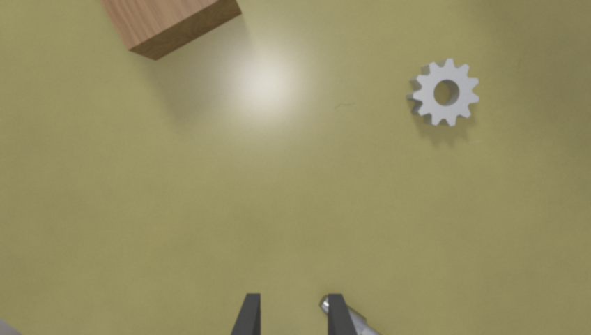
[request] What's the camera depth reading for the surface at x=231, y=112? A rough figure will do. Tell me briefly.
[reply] The distance from the camera to the surface at x=231, y=112 is 20 cm.
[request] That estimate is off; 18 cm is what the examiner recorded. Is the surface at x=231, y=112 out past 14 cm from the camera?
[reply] yes
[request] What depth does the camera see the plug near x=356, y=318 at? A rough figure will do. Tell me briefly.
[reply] The distance between the lens and the plug near x=356, y=318 is 19 cm.
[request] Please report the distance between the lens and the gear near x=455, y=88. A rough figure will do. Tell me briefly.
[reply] The camera sees the gear near x=455, y=88 at a depth of 17 cm.
